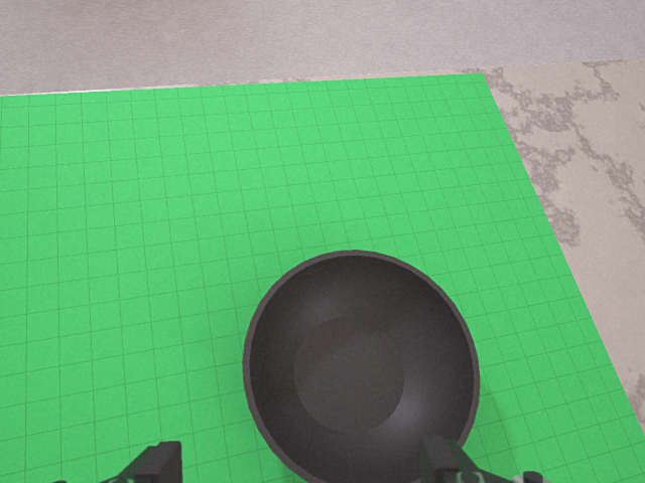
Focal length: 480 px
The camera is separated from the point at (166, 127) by 28 centimetres.
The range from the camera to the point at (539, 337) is 26.7 centimetres.
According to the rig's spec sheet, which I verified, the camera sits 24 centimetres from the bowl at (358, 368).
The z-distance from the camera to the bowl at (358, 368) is 24 centimetres.
